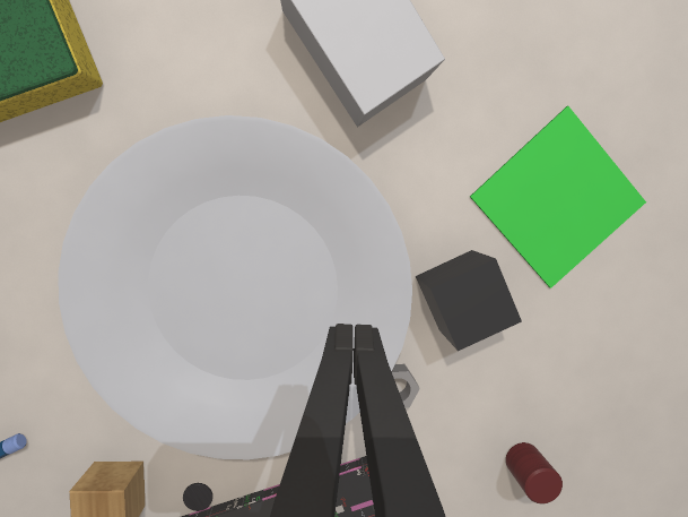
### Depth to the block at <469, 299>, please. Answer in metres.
0.267 meters

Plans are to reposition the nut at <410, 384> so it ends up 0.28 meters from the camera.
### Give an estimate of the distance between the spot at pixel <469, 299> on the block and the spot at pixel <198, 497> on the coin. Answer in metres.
0.233 meters

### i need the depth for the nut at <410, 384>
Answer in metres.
0.303 meters

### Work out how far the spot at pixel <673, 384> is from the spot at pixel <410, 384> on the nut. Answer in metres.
0.196 meters

